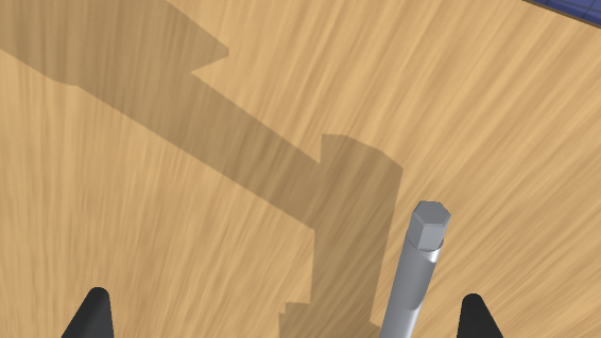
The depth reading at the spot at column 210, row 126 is 134 mm.
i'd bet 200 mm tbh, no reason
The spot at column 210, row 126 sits 134 mm from the camera.
